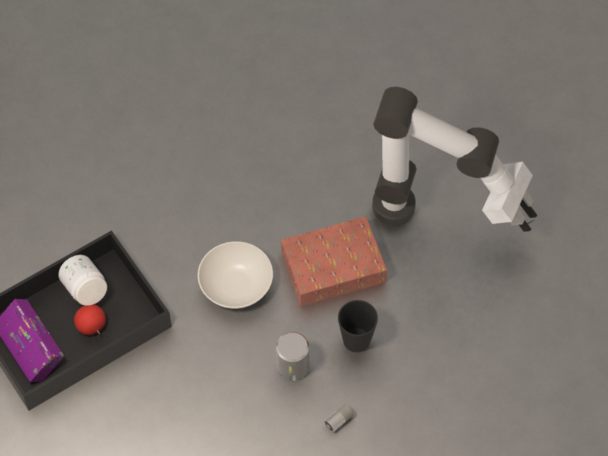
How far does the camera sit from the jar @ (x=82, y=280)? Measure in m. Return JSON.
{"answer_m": 3.81}
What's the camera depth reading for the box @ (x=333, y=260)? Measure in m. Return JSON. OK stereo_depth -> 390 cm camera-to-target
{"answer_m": 3.9}
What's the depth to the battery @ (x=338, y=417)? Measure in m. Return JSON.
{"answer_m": 3.73}
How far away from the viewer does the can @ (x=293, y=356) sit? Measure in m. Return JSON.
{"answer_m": 3.72}
